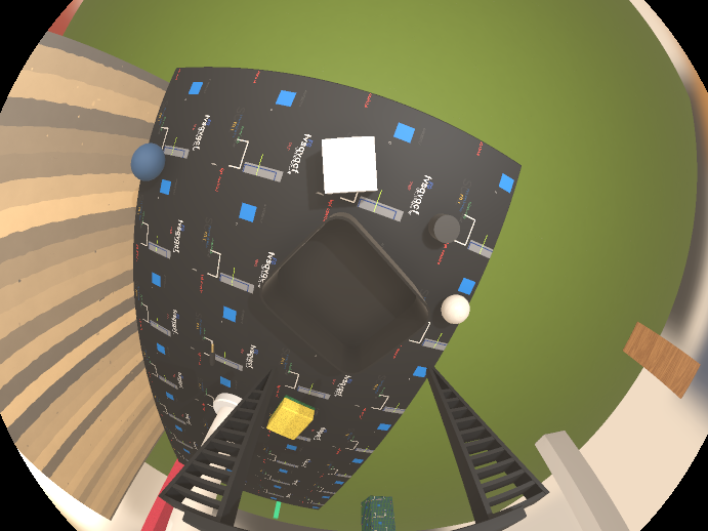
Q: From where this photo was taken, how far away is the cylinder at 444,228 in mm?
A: 271mm
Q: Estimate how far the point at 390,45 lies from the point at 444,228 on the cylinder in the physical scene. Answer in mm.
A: 993mm
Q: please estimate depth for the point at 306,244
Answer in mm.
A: 299mm
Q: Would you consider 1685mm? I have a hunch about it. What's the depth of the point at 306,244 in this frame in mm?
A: 299mm
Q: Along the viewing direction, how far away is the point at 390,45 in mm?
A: 716mm
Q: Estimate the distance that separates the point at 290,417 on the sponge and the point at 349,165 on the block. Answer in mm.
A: 400mm
